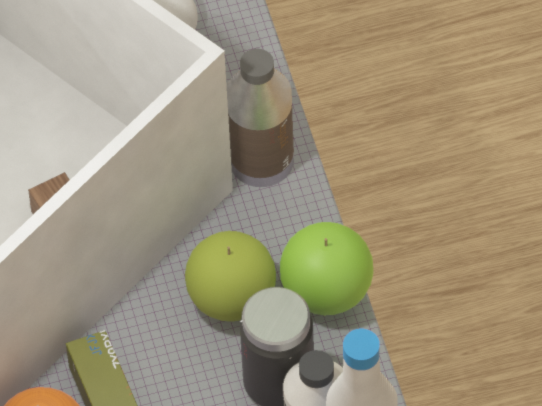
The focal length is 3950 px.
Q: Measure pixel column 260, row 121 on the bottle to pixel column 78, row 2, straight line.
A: Straight line: 19 cm.
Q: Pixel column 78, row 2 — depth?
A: Maybe 352 cm.
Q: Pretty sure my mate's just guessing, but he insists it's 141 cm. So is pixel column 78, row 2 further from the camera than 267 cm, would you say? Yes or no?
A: Yes.
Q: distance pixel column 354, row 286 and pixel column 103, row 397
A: It's about 24 cm.
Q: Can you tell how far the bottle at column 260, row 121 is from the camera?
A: Depth: 350 cm.
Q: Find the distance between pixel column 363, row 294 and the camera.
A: Around 348 cm.
